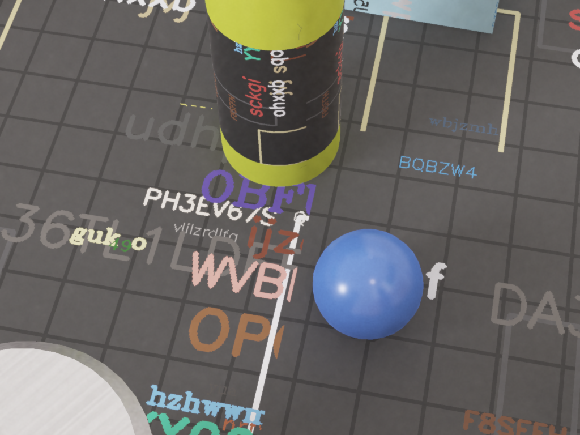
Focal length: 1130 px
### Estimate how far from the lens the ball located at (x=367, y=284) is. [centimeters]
38.6 cm

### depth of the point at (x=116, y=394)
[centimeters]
28.9 cm

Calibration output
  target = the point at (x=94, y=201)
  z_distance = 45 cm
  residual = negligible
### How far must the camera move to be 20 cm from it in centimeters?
25 cm

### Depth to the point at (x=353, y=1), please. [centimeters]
49.5 cm

